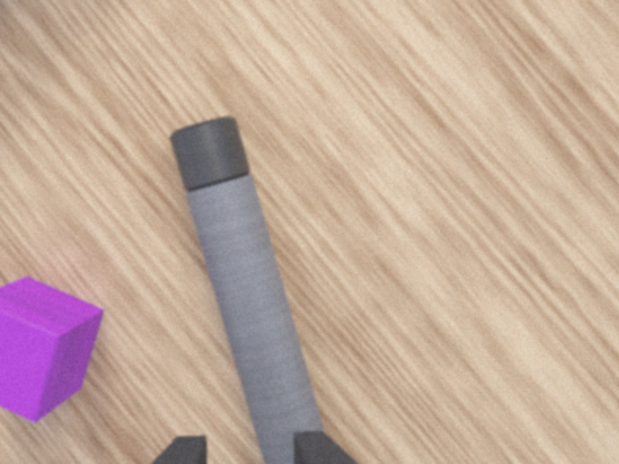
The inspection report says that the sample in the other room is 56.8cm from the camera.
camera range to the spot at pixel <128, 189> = 18.9cm
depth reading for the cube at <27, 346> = 17.4cm
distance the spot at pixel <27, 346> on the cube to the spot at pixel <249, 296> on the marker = 5.5cm
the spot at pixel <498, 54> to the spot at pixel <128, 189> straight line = 9.6cm
